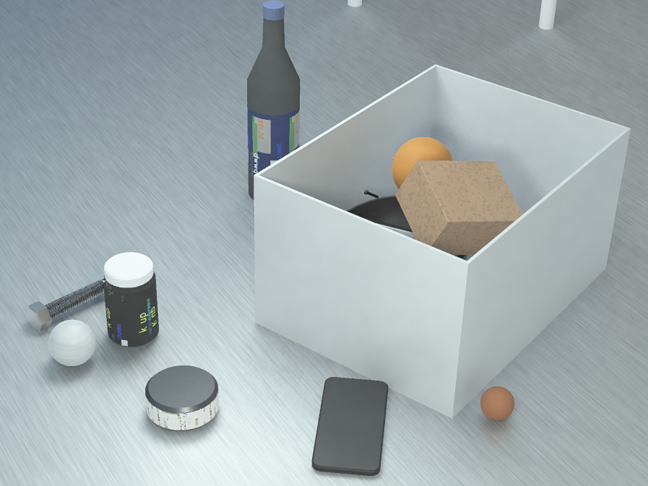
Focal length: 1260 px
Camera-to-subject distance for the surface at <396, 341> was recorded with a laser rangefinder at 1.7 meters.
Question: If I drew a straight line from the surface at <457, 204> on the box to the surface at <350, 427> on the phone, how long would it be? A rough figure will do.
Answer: 0.3 meters

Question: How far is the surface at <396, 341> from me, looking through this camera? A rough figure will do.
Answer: 1.7 meters

